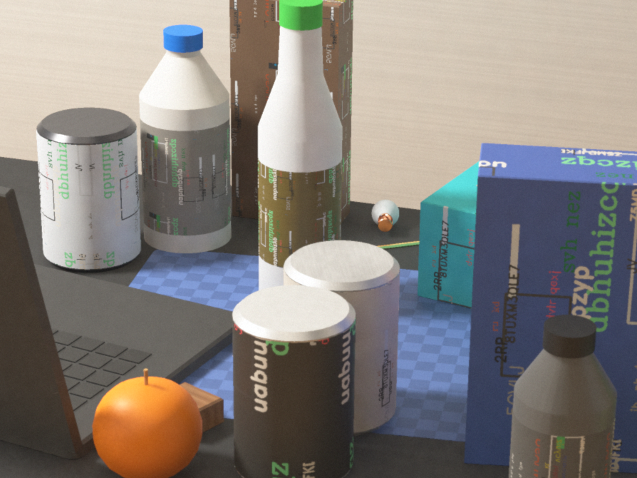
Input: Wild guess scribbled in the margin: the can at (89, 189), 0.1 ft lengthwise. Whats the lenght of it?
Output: Around 0.4 ft
